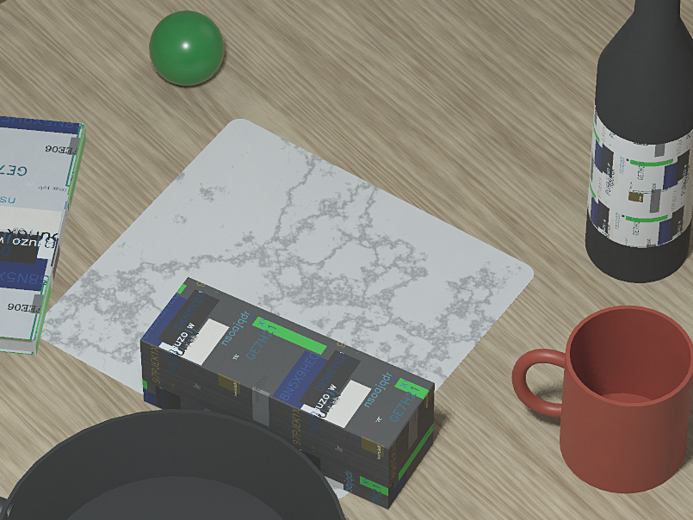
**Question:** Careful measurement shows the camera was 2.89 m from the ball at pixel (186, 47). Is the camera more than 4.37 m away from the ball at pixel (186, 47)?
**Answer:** Nope.

